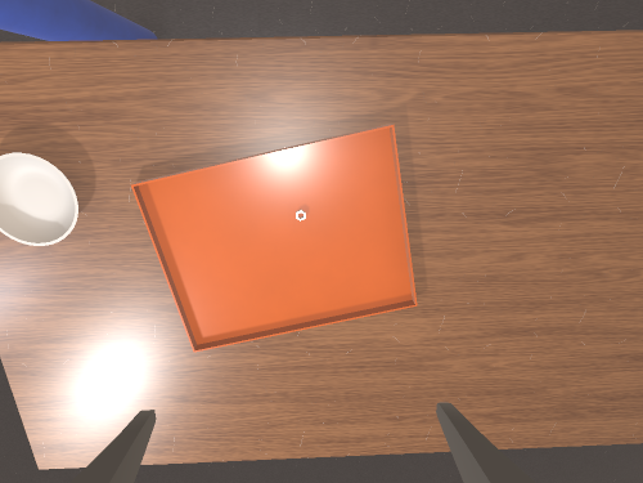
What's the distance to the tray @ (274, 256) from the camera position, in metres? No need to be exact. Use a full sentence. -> The tray @ (274, 256) is at a depth of 0.42 meters.
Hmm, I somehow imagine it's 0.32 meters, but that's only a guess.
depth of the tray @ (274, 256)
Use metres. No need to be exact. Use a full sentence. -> The tray @ (274, 256) sits 0.42 meters from the camera.
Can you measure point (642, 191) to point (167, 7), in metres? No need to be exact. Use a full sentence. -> Measured in 3D, the distance from point (642, 191) to point (167, 7) is 1.12 meters.
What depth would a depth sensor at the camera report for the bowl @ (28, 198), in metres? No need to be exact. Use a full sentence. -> The bowl @ (28, 198) sits 0.38 meters from the camera.
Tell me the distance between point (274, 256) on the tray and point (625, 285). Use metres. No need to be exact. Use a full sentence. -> Point (274, 256) on the tray and point (625, 285) are 0.4 meters apart.
